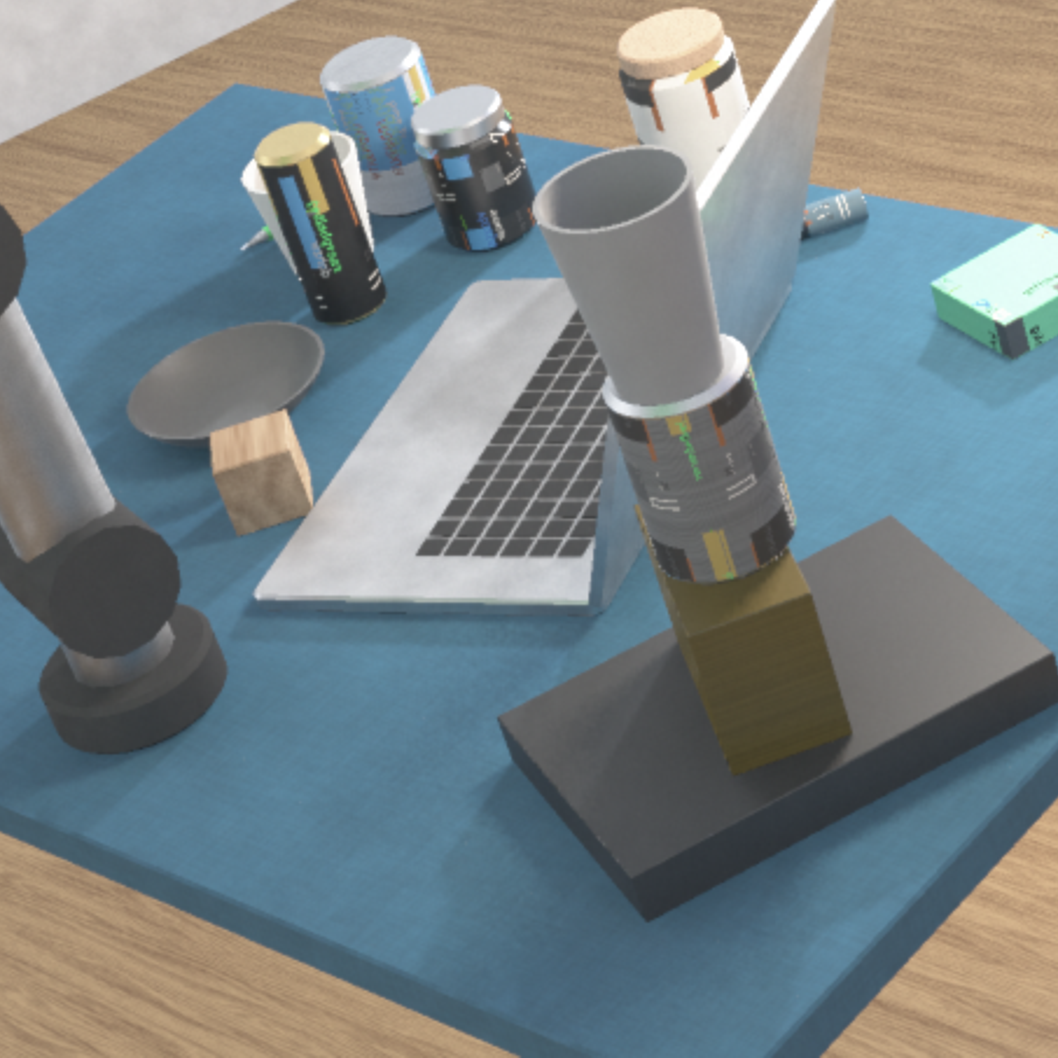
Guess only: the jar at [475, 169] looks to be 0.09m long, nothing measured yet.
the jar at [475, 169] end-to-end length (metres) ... 0.11
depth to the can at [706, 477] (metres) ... 1.64
